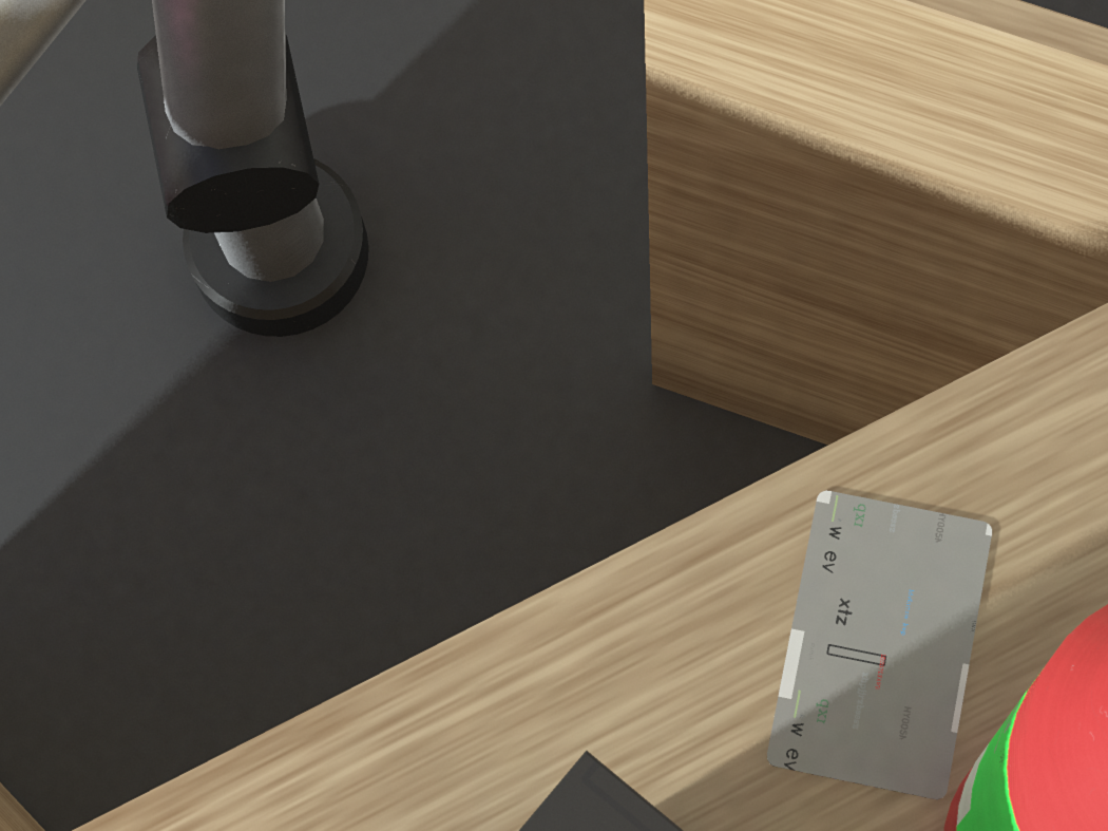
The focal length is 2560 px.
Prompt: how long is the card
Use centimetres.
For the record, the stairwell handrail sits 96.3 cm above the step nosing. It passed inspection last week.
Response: That's around 8.6 cm.

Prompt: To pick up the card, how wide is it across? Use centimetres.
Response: Somewhere near 5.4 cm.

